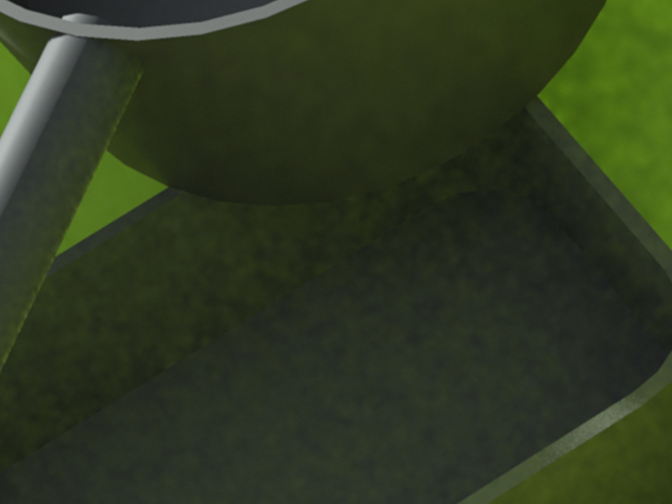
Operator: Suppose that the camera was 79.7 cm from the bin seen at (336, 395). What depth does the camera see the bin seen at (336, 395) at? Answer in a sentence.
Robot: It's 79.7 cm.
